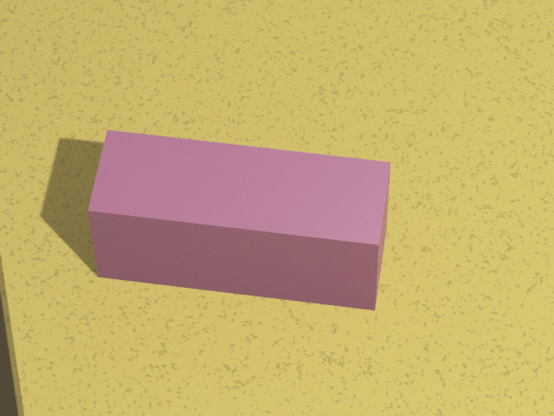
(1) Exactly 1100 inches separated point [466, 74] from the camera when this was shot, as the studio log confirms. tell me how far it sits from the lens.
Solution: It looks closer to 30.1 inches, so I'd double-check that 1100 inches.
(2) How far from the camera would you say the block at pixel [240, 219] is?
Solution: Roughly 26.8 inches from the viewpoint.
